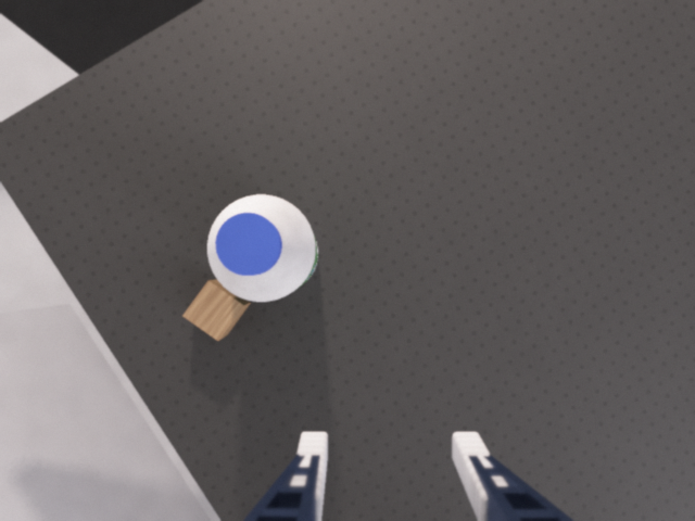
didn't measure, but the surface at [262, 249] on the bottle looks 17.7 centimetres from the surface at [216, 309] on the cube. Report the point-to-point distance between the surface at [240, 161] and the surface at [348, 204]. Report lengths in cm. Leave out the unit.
9.3
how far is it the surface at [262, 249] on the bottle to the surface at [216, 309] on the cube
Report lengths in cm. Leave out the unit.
13.8
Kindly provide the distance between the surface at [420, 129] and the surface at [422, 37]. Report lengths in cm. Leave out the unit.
7.6
